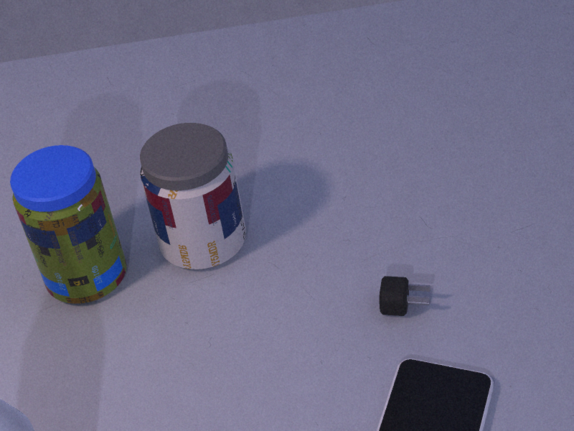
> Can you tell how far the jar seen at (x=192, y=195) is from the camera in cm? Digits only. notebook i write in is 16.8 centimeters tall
91.5
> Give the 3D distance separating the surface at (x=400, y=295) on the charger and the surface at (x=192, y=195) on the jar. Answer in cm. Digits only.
19.2
